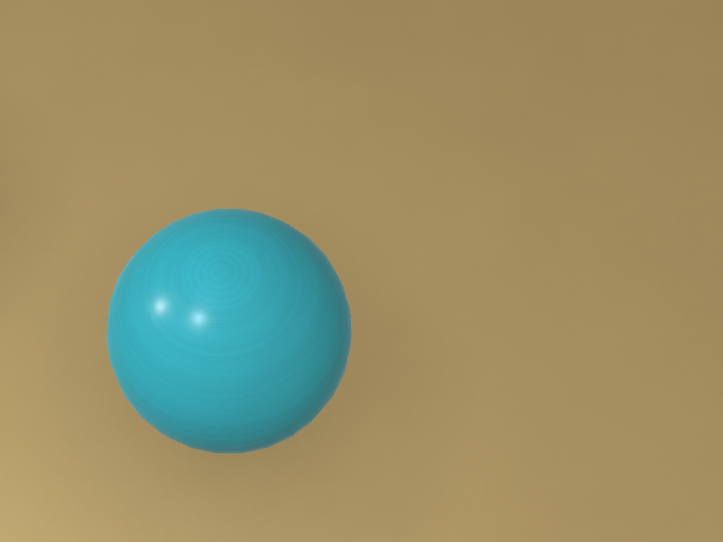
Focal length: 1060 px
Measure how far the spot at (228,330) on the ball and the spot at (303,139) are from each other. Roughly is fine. 4 inches
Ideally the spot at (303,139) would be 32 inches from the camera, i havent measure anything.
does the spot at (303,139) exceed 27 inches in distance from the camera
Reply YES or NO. NO
